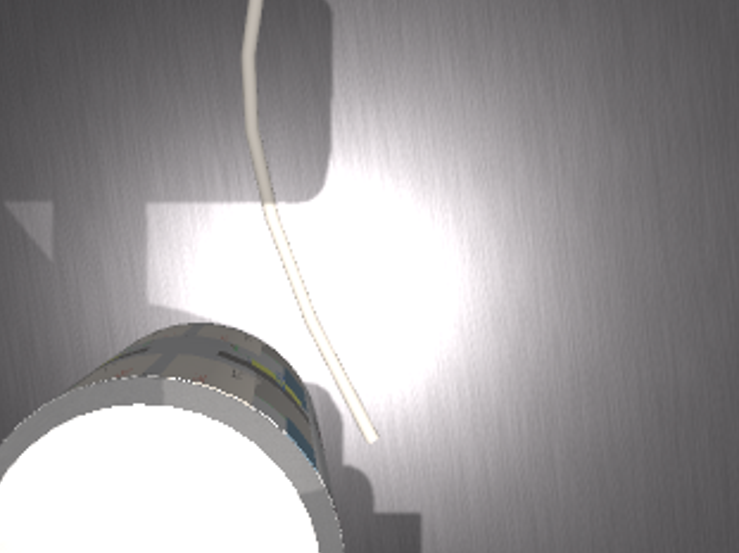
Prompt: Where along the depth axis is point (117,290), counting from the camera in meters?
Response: 0.278 m

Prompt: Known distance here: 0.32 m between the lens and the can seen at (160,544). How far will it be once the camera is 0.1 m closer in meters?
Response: 0.22 m

